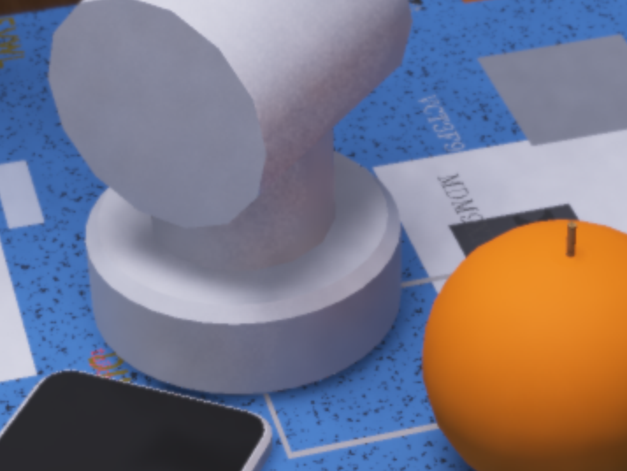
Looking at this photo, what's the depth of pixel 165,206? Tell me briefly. 66 cm from the camera.
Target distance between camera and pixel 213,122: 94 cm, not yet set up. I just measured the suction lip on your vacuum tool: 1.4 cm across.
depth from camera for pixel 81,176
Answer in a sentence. I'd say 78.6 cm.
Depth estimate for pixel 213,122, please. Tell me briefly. Looks like 63.1 cm.
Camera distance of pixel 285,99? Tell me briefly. Roughly 63.1 cm from the viewpoint.
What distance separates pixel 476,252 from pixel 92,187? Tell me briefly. 18.9 cm or so.
